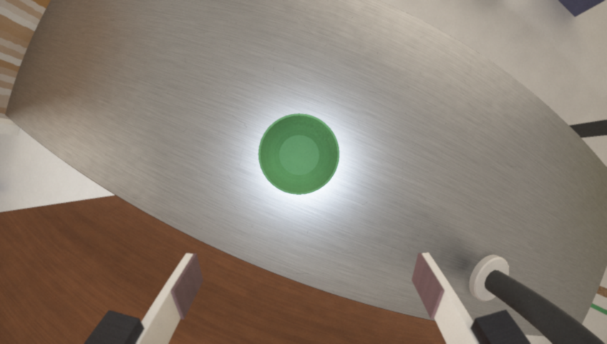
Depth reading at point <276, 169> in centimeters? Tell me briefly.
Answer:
Roughly 39 cm from the viewpoint.
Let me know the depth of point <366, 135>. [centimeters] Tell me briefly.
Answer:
The camera is 40 cm from point <366, 135>.
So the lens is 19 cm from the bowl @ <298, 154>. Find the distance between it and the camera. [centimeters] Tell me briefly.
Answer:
It's 19 cm away.
